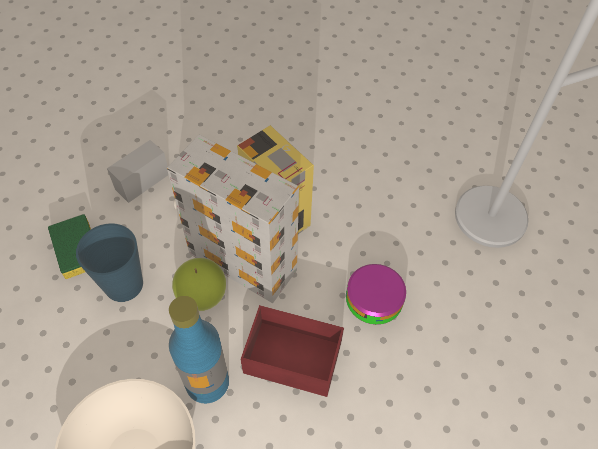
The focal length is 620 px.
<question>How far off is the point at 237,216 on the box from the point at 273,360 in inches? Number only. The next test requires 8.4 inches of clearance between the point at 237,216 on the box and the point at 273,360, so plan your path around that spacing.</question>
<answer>8.9</answer>
